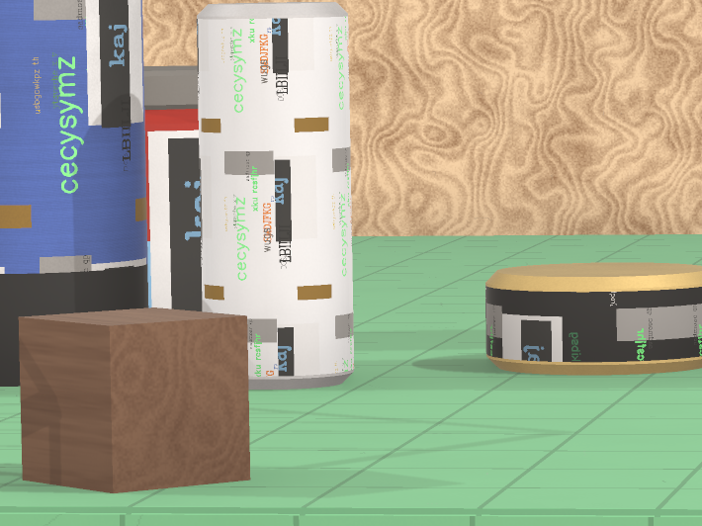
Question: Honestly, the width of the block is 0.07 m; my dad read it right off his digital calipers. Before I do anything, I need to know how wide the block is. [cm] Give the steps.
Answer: Real size = 7.0 cm (given)
So the width is 7.0 cm.
